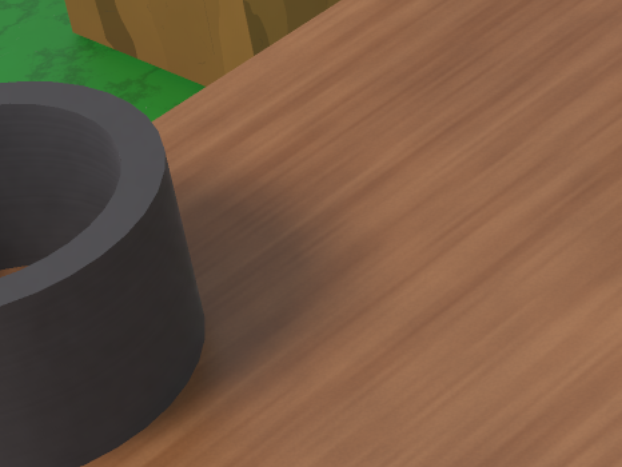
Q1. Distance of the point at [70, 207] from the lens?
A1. 55 cm.

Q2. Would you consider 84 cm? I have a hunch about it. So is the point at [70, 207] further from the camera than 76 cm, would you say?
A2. No.

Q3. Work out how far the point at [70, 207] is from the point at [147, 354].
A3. 7 cm.

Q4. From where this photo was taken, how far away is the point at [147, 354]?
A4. 50 cm.

